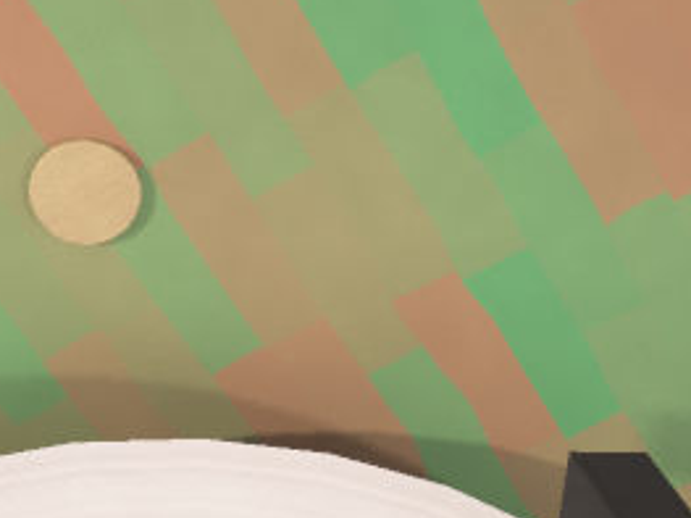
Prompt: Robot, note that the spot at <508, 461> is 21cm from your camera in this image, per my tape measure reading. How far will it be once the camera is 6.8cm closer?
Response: 14.2cm

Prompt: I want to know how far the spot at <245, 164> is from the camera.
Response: 17.7cm

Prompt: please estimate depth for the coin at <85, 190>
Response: 17.3cm

